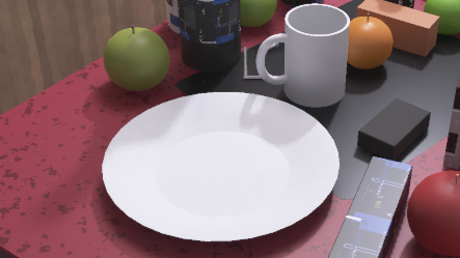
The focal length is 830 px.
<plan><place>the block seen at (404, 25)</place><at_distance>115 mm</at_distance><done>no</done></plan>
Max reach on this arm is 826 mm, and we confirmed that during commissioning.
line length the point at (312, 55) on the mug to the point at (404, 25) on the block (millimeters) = 184
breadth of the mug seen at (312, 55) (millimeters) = 101
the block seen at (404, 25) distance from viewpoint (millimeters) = 1071
